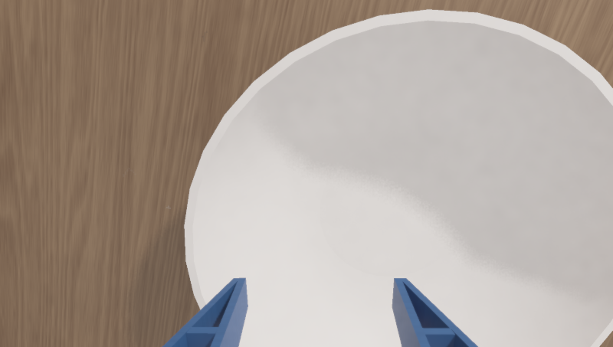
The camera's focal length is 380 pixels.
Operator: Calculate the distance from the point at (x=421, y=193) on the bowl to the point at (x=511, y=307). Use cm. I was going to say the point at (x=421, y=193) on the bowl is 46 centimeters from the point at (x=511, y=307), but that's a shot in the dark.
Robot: 6.5 centimeters
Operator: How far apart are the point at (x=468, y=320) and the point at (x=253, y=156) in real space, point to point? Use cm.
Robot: 12.7 centimeters
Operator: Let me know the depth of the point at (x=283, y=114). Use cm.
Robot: 14.4 centimeters
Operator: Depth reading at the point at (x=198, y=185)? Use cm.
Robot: 13.1 centimeters
